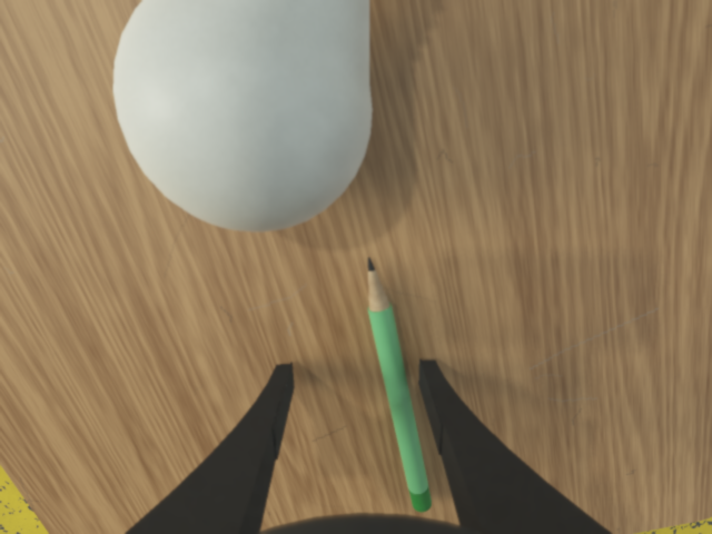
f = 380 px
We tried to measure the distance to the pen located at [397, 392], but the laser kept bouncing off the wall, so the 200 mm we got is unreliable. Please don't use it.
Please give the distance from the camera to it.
Estimated at 129 mm.
